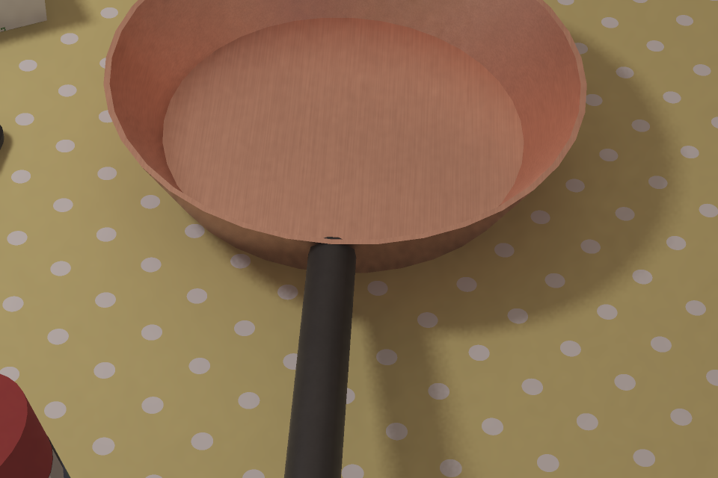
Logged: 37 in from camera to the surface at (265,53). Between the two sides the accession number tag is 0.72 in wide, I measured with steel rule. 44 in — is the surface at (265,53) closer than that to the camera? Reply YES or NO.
YES.
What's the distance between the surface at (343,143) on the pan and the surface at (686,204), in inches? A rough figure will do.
Approximately 7 in.
